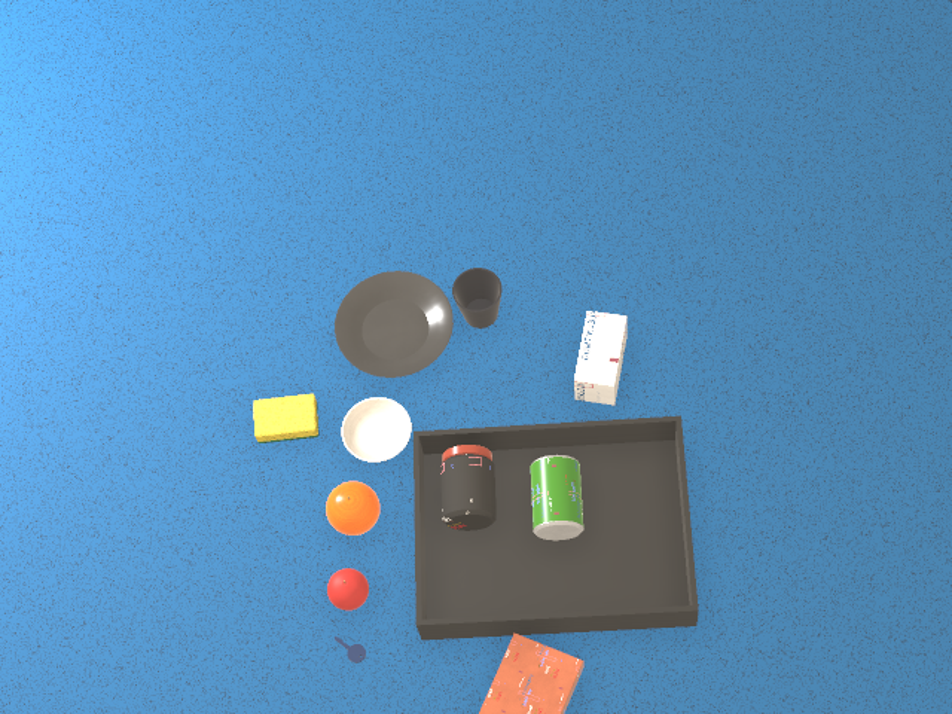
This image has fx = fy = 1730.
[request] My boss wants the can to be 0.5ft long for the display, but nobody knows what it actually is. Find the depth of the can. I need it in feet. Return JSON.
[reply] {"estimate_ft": 8.3}
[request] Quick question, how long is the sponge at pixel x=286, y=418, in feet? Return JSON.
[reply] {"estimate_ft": 0.3}
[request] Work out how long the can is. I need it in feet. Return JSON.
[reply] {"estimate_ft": 0.4}
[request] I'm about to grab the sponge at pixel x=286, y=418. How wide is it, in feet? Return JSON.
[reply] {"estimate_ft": 0.2}
